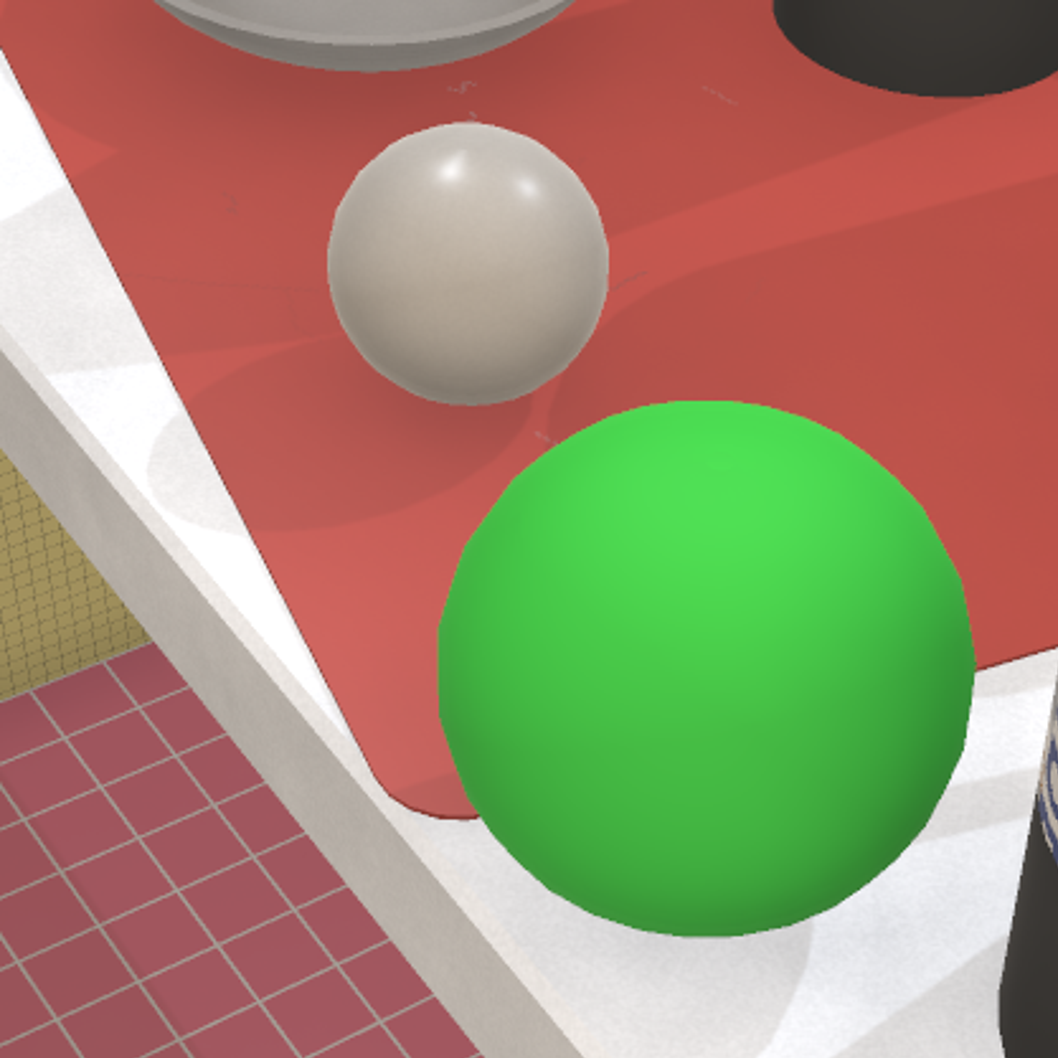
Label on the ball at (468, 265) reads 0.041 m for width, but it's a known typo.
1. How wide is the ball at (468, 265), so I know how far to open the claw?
My estimate is 0.042 m.
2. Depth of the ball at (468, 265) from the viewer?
Somewhere near 0.4 m.
